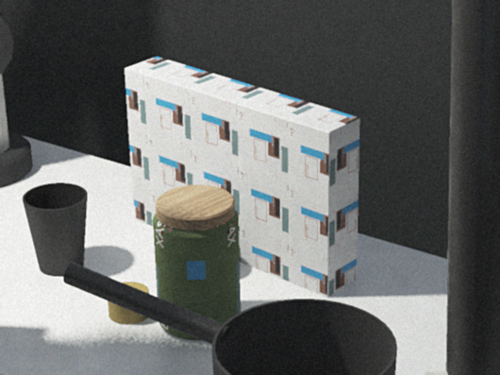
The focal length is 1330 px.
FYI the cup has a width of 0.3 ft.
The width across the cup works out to 0.3 ft.
